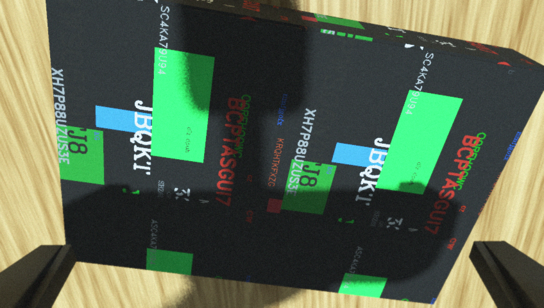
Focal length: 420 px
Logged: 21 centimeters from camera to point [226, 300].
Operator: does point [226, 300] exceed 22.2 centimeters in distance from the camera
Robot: No
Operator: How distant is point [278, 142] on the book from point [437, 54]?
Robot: 5.5 centimeters
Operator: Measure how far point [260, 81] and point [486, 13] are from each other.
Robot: I get 8.2 centimeters.
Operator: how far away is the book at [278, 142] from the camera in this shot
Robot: Depth: 13.9 centimeters.
